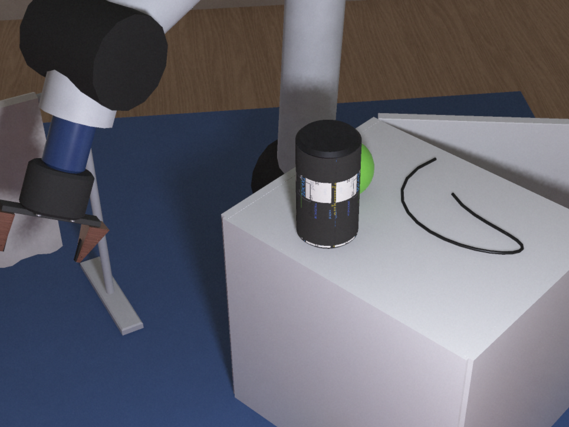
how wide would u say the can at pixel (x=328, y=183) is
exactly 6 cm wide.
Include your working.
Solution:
True span = 6.0 cm (given)
There's nothing to calculate: the width is 6.0 cm.
